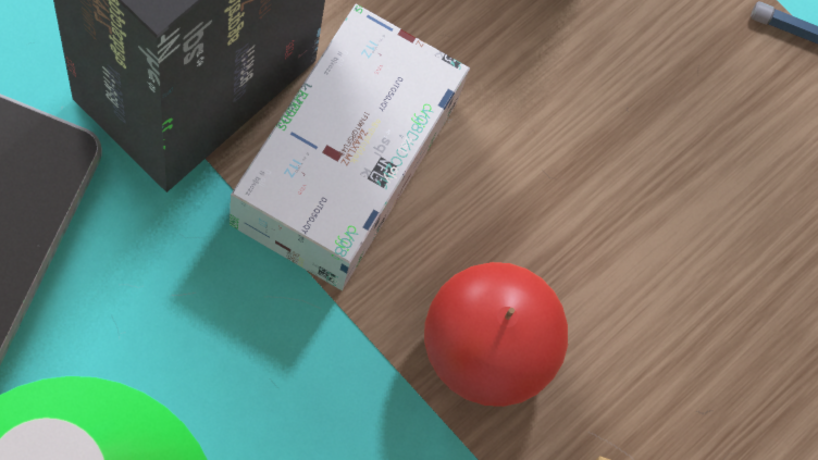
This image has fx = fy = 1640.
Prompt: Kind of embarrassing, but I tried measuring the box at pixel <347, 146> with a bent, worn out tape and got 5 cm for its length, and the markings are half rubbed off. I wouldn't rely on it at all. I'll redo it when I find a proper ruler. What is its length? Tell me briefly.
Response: It's about 11.6 cm long.

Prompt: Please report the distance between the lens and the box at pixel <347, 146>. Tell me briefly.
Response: I'd say 72.3 cm.

